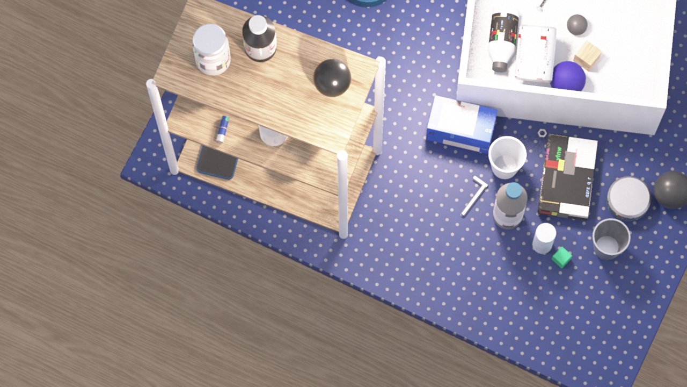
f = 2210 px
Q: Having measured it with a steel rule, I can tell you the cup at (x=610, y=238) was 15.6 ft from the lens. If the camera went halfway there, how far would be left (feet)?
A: 7.8
